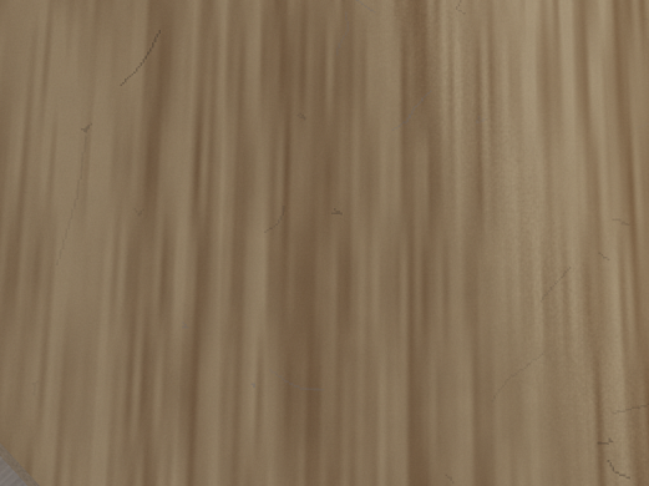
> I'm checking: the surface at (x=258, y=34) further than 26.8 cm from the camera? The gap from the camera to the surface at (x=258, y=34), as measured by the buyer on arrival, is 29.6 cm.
yes
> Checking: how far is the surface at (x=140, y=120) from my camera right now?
roughly 28.7 cm
